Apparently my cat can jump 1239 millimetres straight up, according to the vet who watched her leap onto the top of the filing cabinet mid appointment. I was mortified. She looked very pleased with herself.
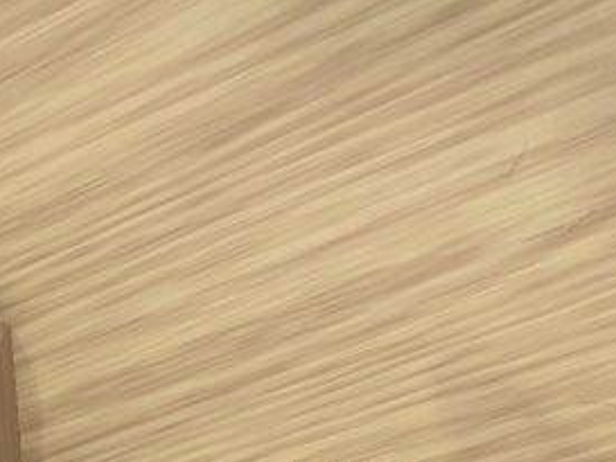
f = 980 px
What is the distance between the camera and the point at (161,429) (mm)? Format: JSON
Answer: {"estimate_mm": 241}
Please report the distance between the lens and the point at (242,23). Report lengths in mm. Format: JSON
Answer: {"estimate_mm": 183}
